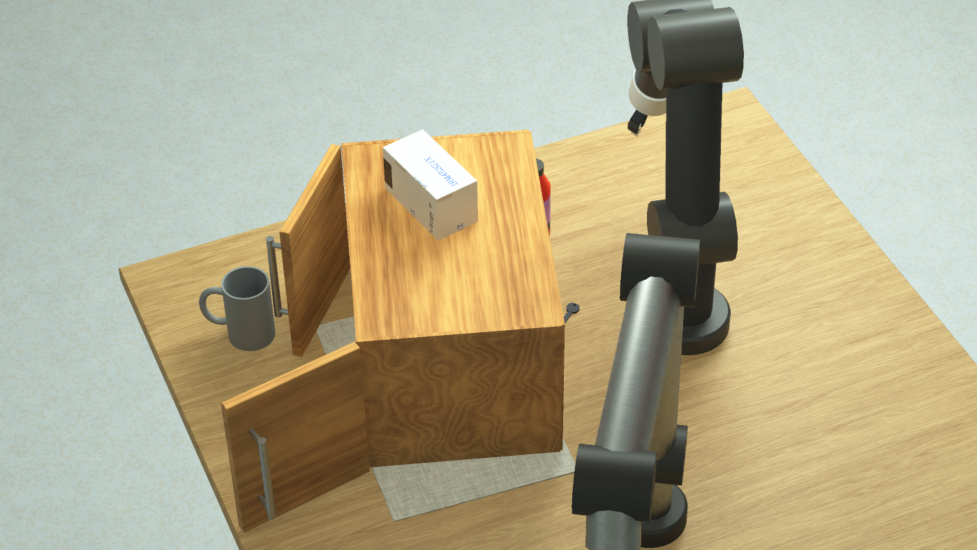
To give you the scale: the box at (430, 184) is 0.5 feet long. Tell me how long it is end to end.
0.5 feet

